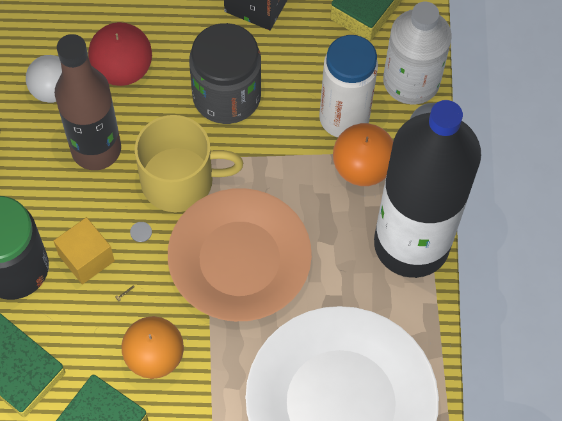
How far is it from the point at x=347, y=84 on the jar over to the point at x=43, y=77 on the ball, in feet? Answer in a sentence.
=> A string stretched from the point at x=347, y=84 on the jar to the point at x=43, y=77 on the ball would measure 1.2 ft.
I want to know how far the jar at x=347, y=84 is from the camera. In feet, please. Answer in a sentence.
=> Seen from the camera, the jar at x=347, y=84 lies at a depth of 4.9 ft.
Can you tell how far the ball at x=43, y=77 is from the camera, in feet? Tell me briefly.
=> The ball at x=43, y=77 sits 5.1 ft from the camera.
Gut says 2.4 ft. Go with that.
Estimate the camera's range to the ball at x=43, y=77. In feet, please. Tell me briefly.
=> The ball at x=43, y=77 sits 5.1 ft from the camera.
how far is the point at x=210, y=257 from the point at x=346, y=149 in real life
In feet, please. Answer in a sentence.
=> Measured in 3D, the distance from the point at x=346, y=149 to the point at x=210, y=257 is 0.6 ft.
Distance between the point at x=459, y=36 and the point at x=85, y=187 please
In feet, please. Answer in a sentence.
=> A string stretched from the point at x=459, y=36 to the point at x=85, y=187 would measure 3.5 ft.
